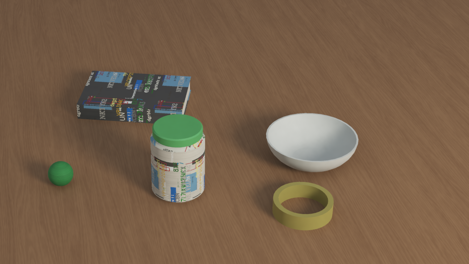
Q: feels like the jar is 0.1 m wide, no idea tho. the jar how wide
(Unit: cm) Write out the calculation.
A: Depth ~ 136.2 cm
Edges: (151, 158), (204, 158)
Size in pixels = 204 - 151 = 53 px
Focal length ~ 890 px
True size = depth * size in pixels / focal length = 136.2 * 53 / 890 = 8.1 cm
